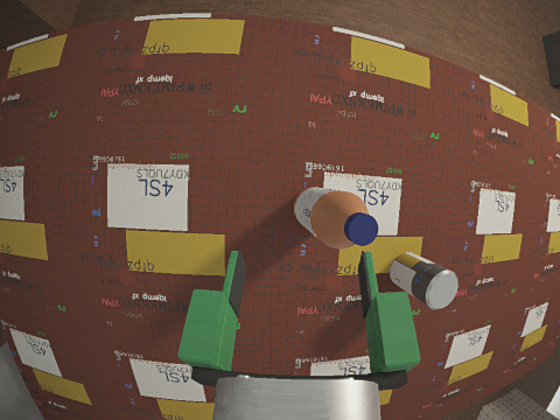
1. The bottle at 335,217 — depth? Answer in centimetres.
26.9 cm
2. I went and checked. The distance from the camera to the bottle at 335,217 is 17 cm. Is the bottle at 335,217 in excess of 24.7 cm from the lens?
No
